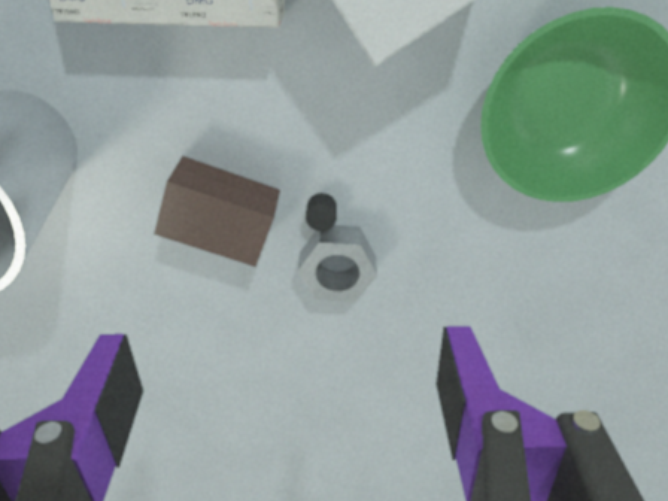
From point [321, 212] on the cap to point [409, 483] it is 25.6 centimeters.
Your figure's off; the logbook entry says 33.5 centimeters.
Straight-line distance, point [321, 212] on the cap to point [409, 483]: 33.5 centimeters.
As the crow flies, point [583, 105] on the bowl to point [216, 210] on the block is 24.5 centimeters.
